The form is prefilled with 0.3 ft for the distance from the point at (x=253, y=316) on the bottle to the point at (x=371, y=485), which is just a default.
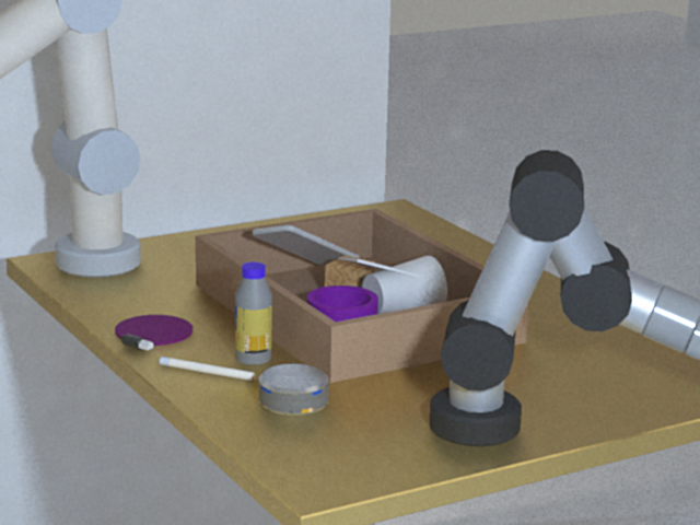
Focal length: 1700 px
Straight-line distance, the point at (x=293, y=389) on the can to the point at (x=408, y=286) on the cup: 1.1 ft.
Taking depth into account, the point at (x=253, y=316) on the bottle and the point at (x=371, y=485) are 1.2 ft apart.
